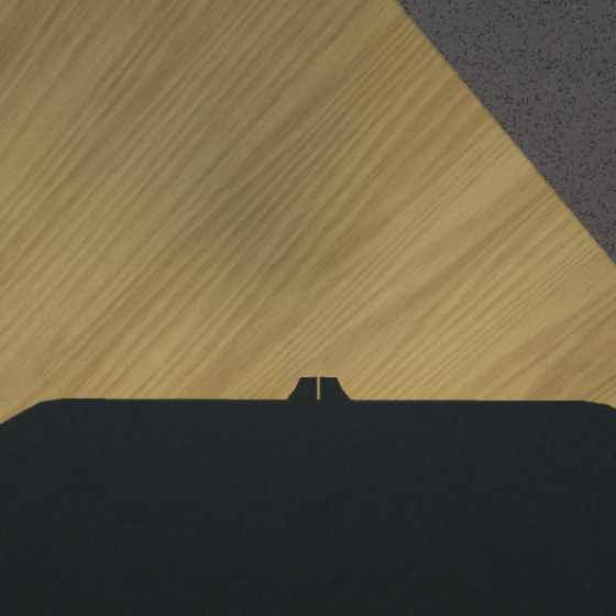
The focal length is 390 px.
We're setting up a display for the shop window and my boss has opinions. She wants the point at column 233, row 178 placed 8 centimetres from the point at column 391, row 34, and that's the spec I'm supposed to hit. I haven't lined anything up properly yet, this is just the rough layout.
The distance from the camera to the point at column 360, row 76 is 16.9 centimetres.
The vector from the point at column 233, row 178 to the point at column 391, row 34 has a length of 9.1 centimetres.
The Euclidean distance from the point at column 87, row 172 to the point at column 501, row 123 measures 101.8 centimetres.
